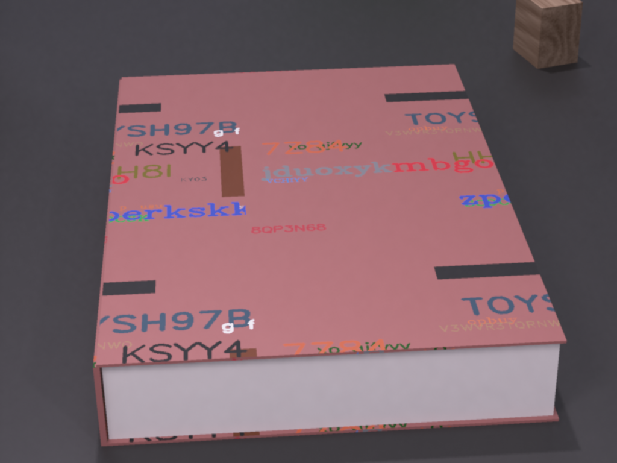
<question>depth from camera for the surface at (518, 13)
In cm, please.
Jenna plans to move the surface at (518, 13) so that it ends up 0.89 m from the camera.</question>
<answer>72.2</answer>
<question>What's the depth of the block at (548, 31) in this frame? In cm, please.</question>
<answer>70.5</answer>
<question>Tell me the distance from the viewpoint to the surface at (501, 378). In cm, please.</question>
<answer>46.1</answer>
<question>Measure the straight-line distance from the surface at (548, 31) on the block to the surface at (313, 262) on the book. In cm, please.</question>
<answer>26.3</answer>
